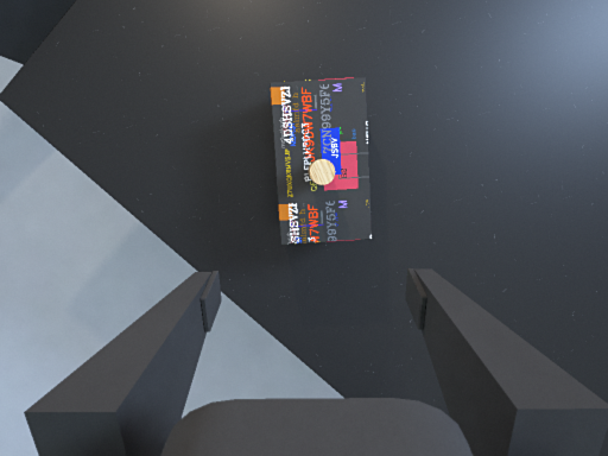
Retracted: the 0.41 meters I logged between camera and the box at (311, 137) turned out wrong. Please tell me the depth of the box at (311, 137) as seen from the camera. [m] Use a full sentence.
The depth of the box at (311, 137) is 0.438 meters.
